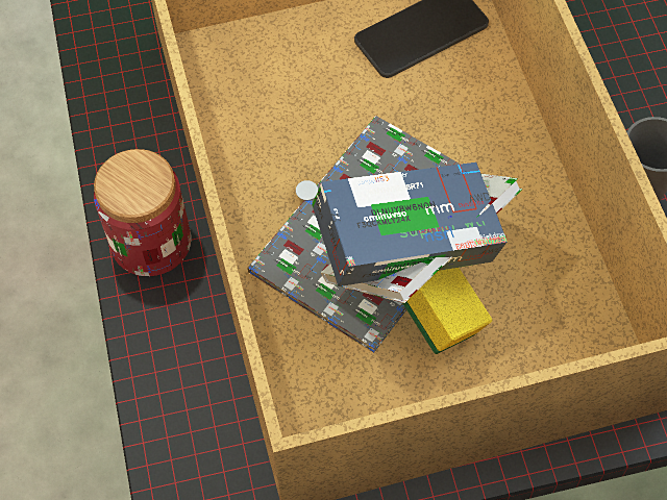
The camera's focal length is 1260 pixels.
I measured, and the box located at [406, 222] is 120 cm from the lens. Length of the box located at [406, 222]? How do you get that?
Depth = 120.0 cm (your figure)
Opposite edges: (322, 235), (493, 208)
Size in pixels = sqrt((493 - 322)**2 + (235 - 208)**2) = 173 px
Actual size = depth * size in pixels / focal length = 120.0 * 173 / 1260 = 16.5 cm
